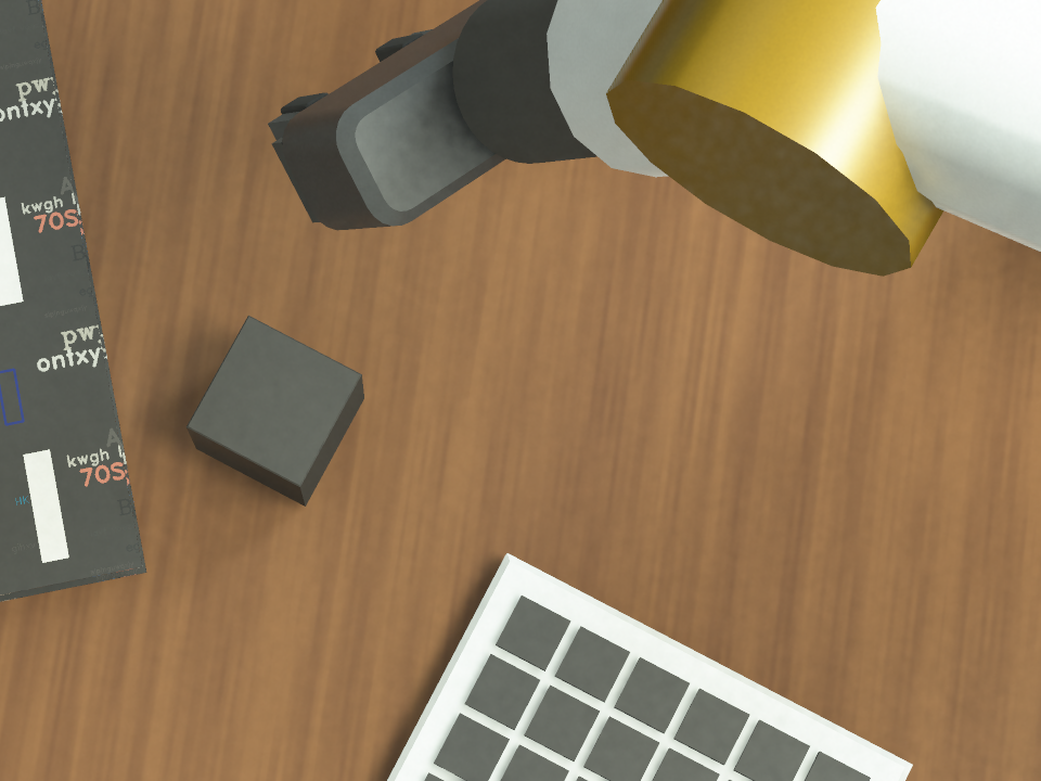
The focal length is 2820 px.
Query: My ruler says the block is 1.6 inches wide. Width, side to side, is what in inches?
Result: 1.6 inches.
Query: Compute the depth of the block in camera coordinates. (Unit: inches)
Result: 31.3 inches.
